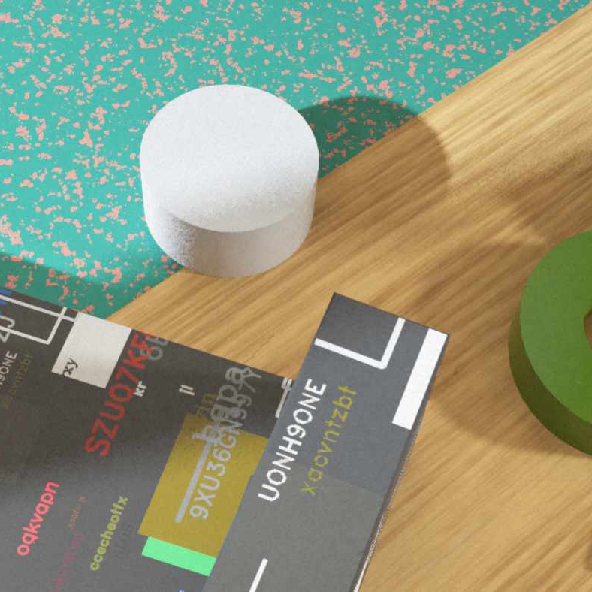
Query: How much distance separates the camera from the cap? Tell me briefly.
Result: The camera is 39.7 centimetres from the cap.
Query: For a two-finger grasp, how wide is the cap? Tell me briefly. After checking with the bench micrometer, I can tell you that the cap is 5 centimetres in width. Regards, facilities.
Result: 5 centimetres wide.
